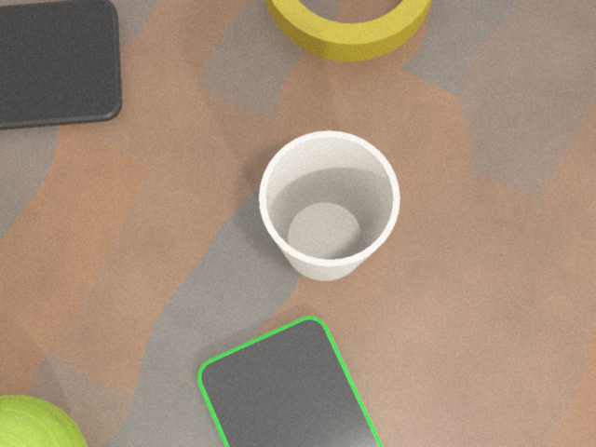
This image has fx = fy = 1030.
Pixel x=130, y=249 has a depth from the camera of 22.6 in.
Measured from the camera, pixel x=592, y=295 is 22.3 in away.
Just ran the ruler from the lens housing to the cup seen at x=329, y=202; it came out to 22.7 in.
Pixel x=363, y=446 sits 21.2 in from the camera.
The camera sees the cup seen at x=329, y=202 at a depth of 22.7 in.
